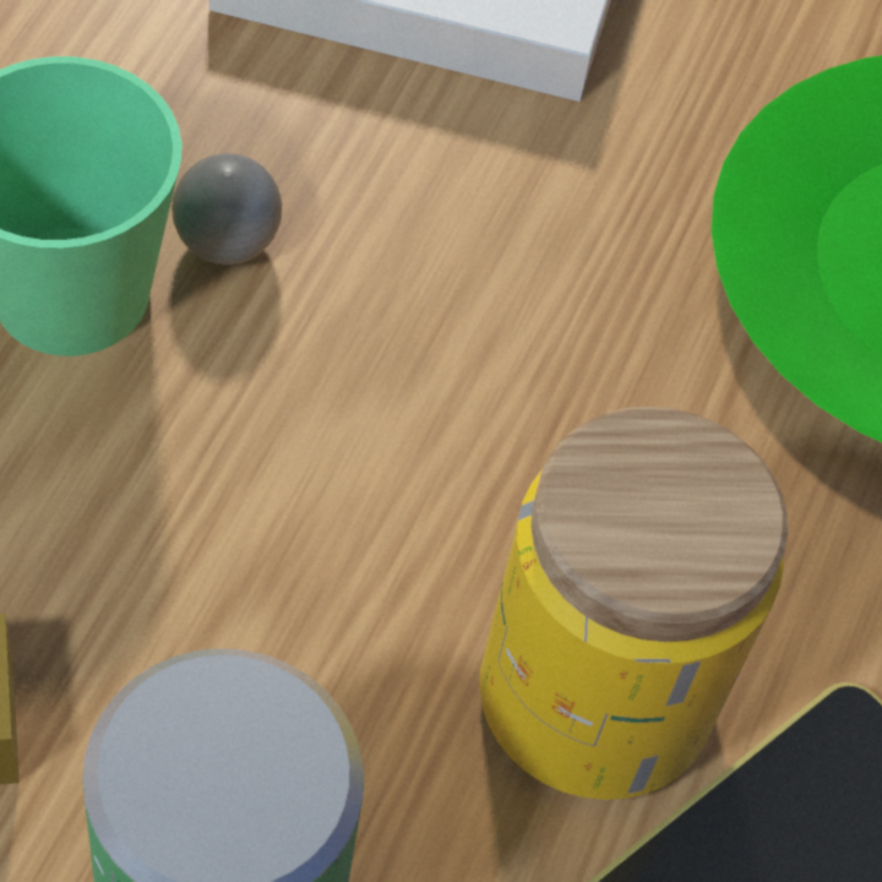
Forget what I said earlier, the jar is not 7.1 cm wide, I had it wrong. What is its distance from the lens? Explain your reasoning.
Physical size: about 7.2 cm
Edge pixels: (504, 571), (757, 635)
Size in pixels = sqrt((757 - 504)^2 + (635 - 571)^2) = 261 px
Focal length: about 2160 px
Depth = focal length * physical size / size in pixels = 2160 * 7.2 / 261 = 59.6 cm
